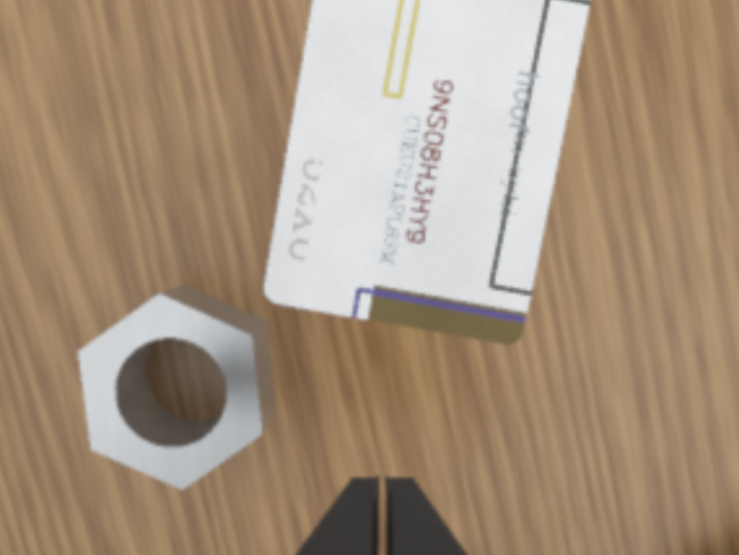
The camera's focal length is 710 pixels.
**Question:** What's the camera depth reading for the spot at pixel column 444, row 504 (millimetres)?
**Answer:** Approx. 151 millimetres.

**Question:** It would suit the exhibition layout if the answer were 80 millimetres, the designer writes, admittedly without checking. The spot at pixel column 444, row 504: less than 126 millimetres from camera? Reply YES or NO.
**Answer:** NO.

